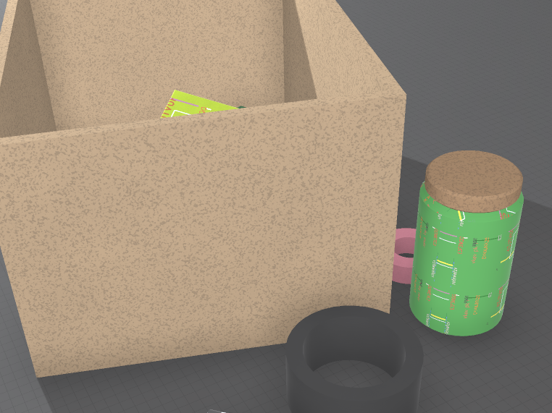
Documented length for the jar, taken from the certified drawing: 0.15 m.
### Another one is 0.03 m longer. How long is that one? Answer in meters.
0.18

